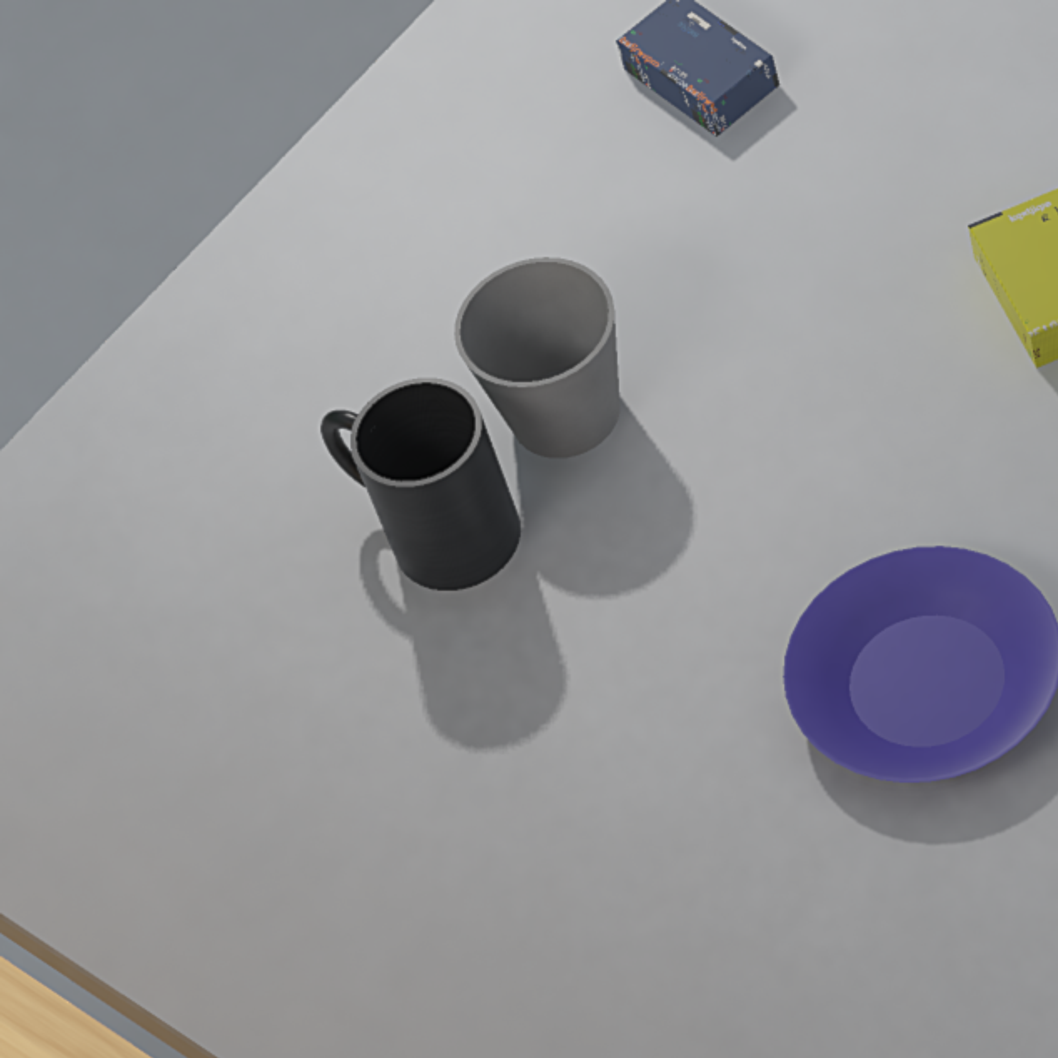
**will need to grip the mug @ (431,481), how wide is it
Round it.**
~7 cm

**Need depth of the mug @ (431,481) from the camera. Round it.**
~215 cm

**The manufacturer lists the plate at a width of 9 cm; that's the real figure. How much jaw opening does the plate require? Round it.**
9 cm

